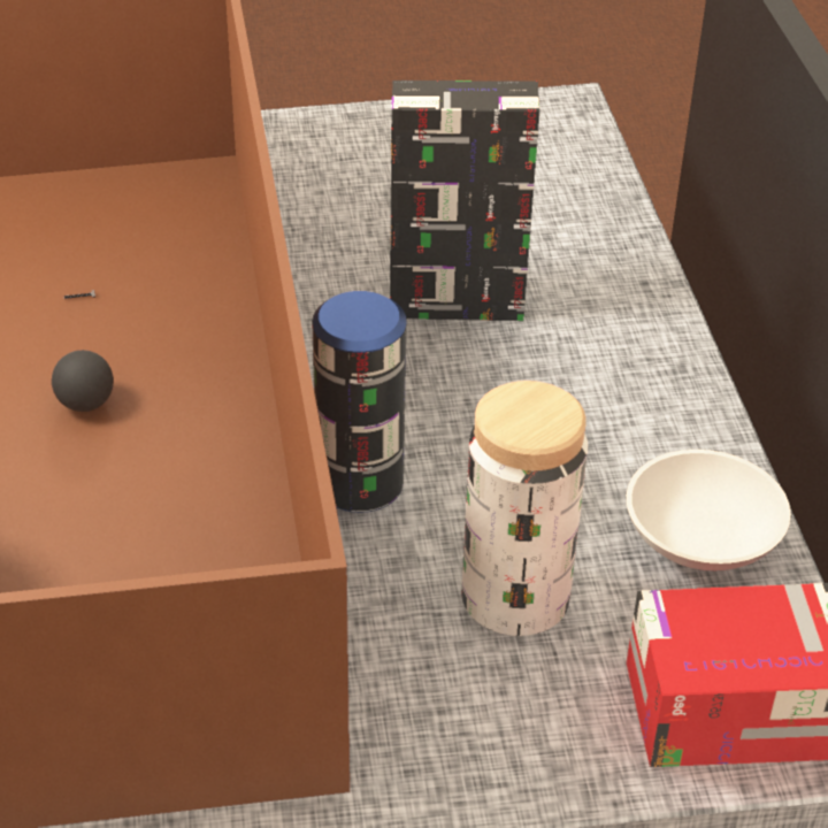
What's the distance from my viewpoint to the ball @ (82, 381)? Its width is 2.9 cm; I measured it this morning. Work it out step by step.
Real size ~ 2.9 cm (given)
Opposite edges: (52, 380), (113, 380)
Size in the image = 113 - 52 = 61 px
Focal length ~ 1680 px
Distance from the camera = focal length * real size / size in the image = 1680 * 2.9 / 61 = 79.9 cm
